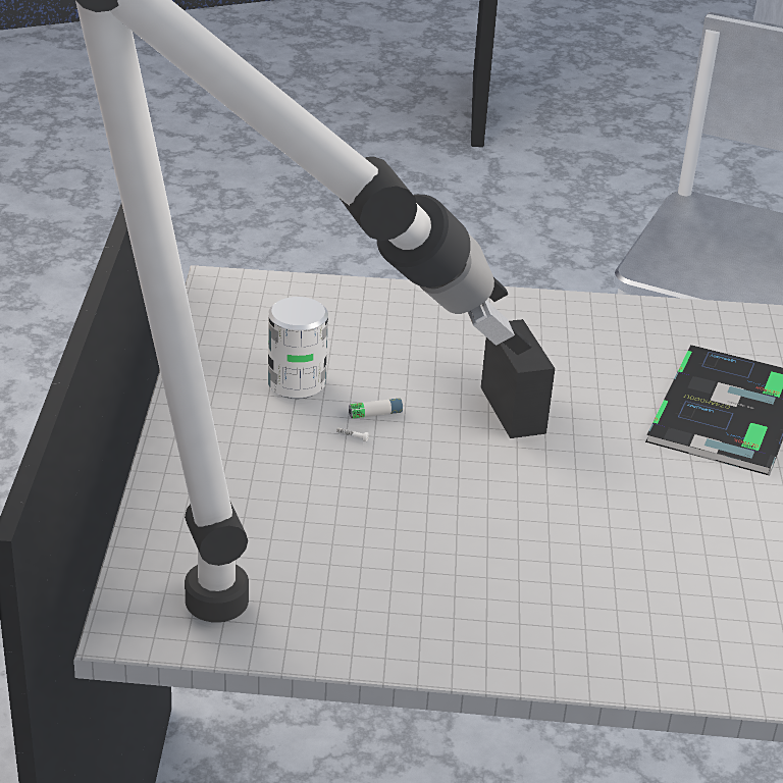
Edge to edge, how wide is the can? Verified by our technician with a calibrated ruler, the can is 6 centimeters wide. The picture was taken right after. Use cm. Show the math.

Actual size = 6.0 cm (from the question)
There's nothing to calculate: the width is 6.0 cm.
